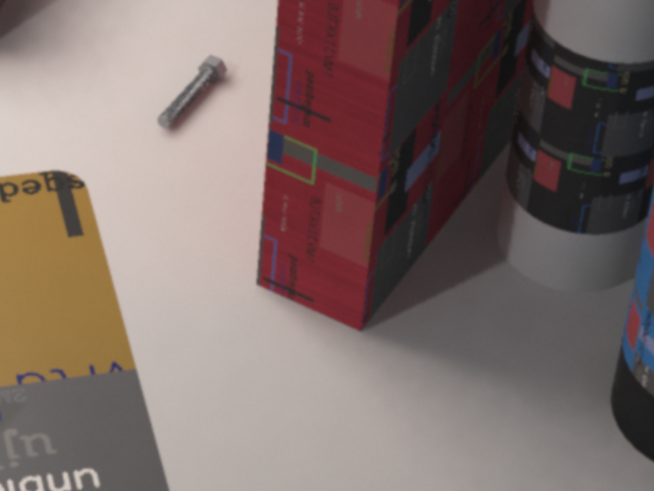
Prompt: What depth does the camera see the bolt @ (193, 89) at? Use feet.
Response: About 4.8 feet.

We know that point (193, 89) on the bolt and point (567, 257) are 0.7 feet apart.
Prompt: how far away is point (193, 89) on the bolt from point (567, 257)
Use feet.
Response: 0.7 feet.

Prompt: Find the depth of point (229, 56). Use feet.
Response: About 4.6 feet.

